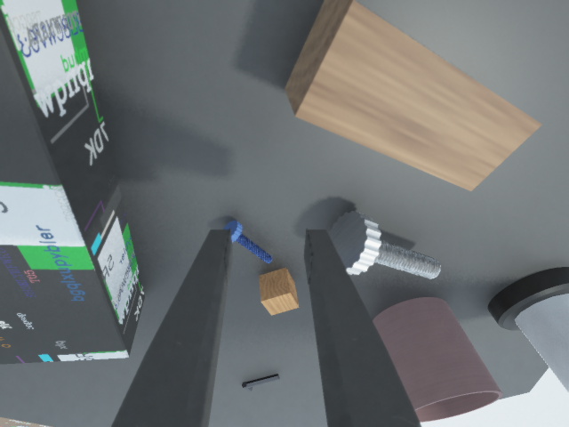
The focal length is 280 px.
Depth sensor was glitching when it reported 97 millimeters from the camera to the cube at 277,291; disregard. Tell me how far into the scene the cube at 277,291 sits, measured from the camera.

About 204 millimeters from the camera.

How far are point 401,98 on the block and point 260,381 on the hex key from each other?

Looks like 368 millimeters.

